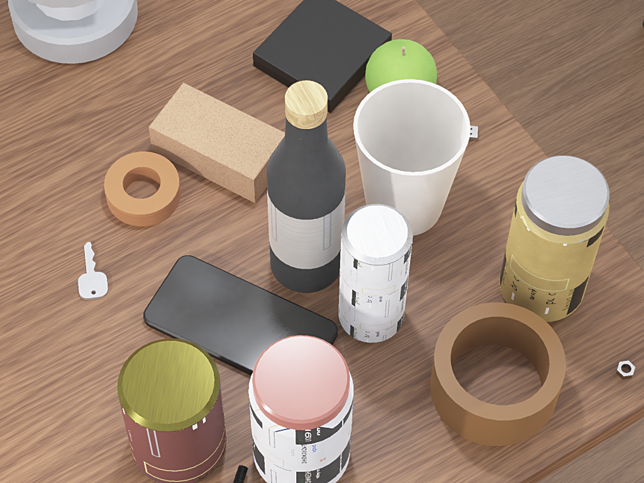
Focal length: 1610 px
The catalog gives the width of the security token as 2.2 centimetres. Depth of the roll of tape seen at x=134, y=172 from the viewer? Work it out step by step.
True span ~ 6.2 cm
Opposite edges: (106, 195), (179, 182)
Apparent span = sqrt((179 - 106)**2 + (195 - 182)**2) = 74 px
Depth = focal length * true span / apparent span = 1610 * 6.2 / 74 = 134.9 cm
